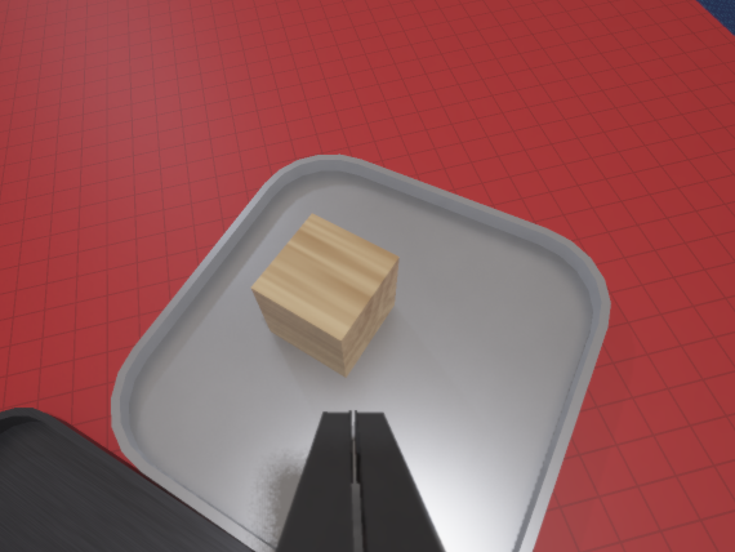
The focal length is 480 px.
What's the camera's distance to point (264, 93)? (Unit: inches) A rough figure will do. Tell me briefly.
Maybe 12 inches.
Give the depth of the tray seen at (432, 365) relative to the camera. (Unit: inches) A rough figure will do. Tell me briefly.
About 8 inches.
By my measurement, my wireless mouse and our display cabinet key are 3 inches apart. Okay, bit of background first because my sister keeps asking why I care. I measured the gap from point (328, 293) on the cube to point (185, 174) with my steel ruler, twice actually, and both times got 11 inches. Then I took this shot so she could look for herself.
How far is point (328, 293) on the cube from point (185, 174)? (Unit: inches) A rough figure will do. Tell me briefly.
From what you told me, 11 inches.
